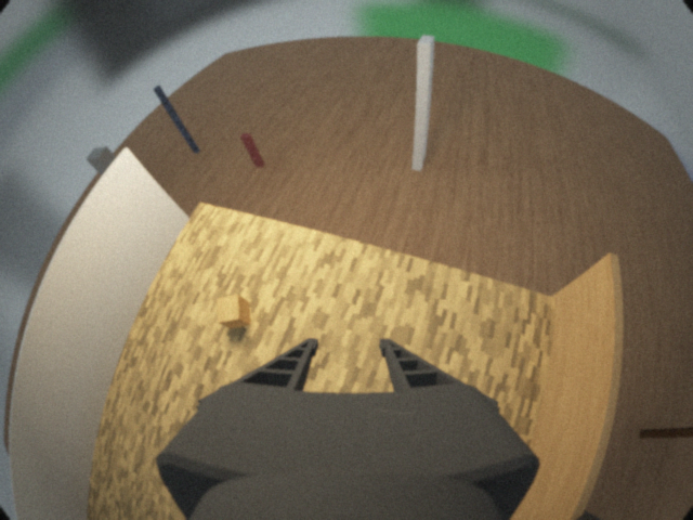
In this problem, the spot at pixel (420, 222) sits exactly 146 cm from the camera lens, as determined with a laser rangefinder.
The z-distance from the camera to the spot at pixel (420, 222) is 146 cm.
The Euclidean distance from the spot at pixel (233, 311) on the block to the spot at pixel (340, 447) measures 44.2 cm.
